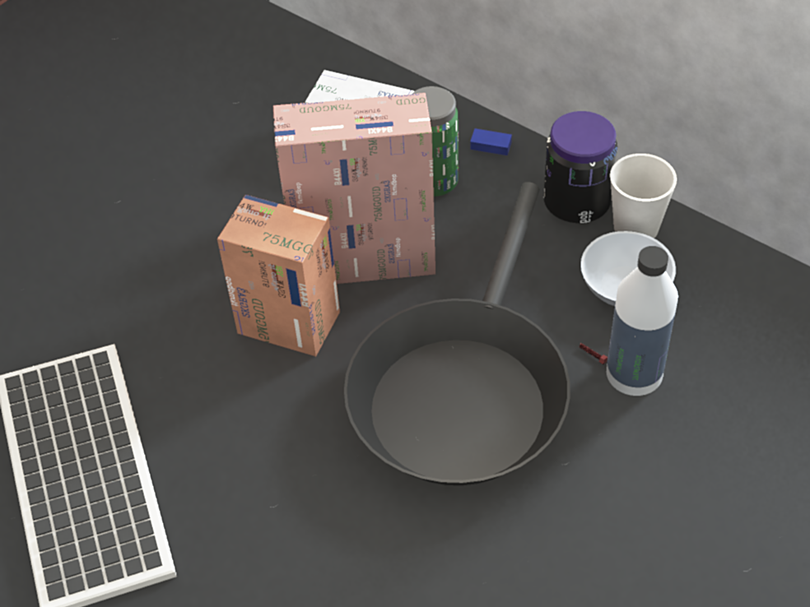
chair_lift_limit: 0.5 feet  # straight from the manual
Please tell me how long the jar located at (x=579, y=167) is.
approx. 0.4 feet

